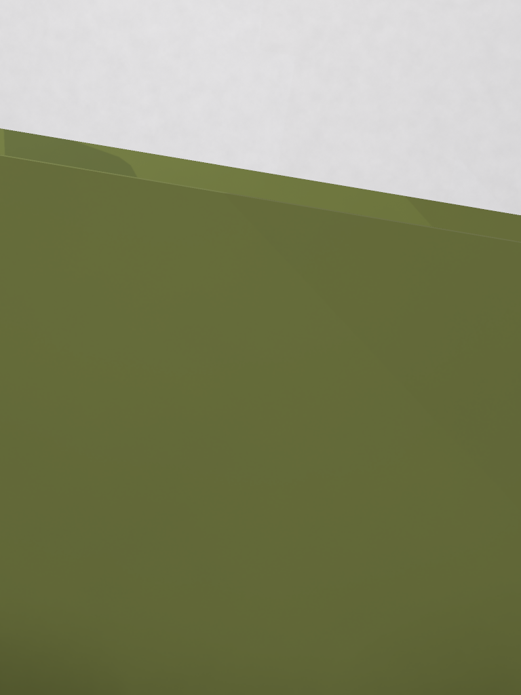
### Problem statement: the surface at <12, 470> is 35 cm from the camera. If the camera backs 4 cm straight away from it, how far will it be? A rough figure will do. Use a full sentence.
It works out to 39 cm.

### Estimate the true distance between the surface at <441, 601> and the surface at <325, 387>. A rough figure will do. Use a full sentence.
The 3D distance between the surface at <441, 601> and the surface at <325, 387> comes to 10 cm.

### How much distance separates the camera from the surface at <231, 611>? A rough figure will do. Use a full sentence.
The scene depth at the surface at <231, 611> is 36 cm.

